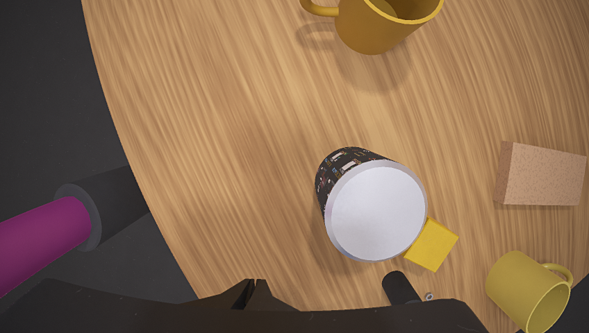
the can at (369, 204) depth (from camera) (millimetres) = 182
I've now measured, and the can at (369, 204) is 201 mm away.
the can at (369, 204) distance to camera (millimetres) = 201
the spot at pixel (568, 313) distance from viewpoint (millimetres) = 1138
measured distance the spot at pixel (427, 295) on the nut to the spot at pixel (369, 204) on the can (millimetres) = 242
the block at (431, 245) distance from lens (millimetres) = 282
